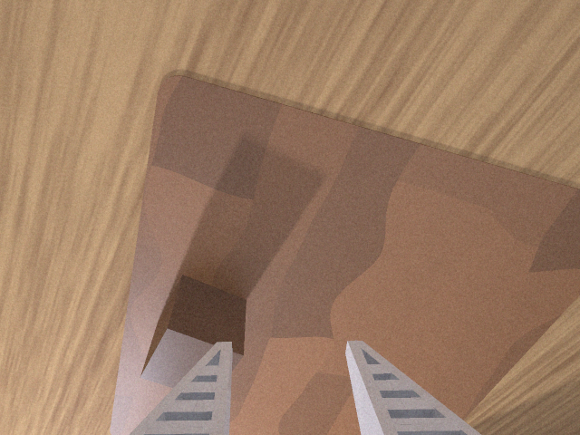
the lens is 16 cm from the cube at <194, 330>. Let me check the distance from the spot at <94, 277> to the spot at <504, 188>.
19.4 cm
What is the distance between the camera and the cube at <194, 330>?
16 cm
